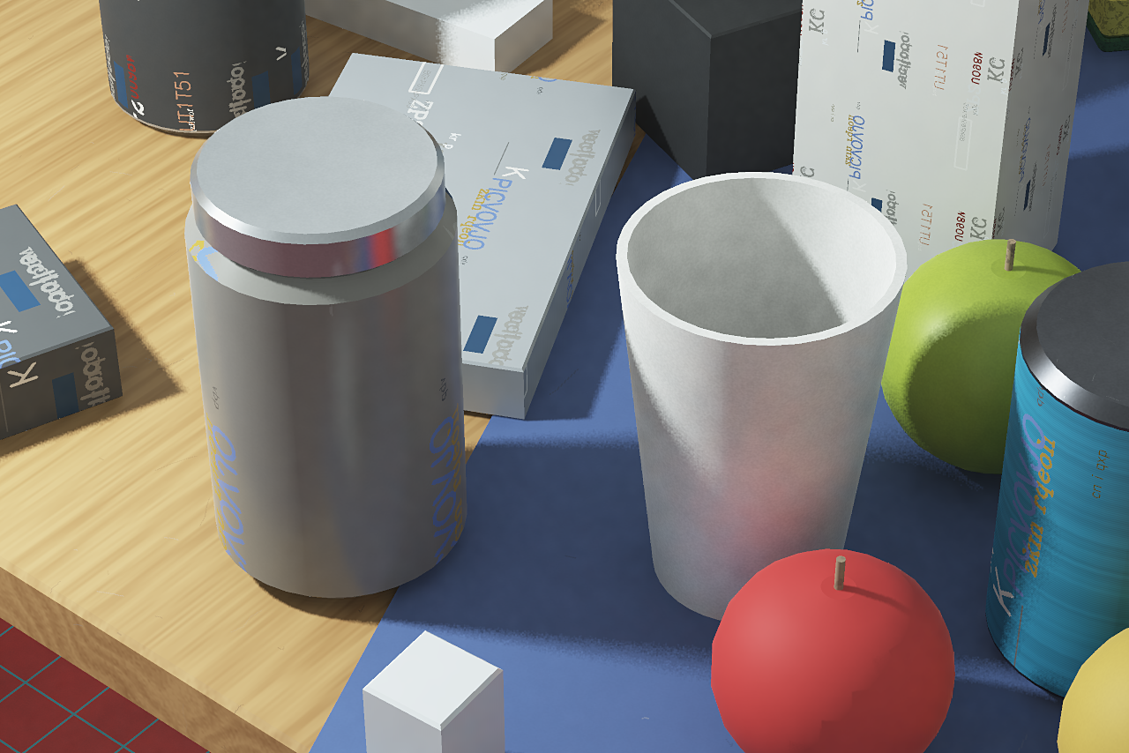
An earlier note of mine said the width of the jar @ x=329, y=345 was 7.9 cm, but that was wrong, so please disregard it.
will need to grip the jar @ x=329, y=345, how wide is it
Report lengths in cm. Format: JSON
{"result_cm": 7.4}
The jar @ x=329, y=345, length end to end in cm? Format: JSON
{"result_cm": 14.6}
